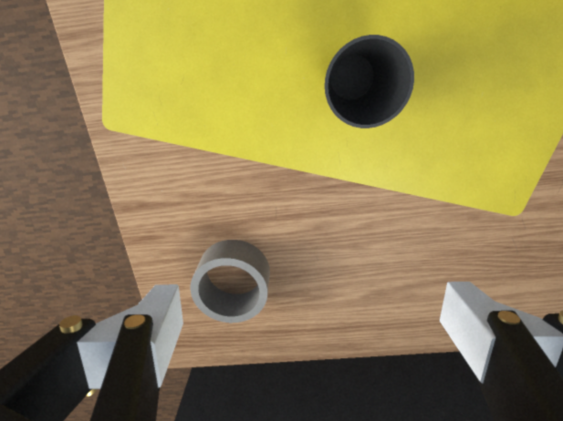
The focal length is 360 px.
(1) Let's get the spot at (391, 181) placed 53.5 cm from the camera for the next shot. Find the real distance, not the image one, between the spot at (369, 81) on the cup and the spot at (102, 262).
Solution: Approximately 114.9 cm
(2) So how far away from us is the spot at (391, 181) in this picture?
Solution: Approximately 43.5 cm
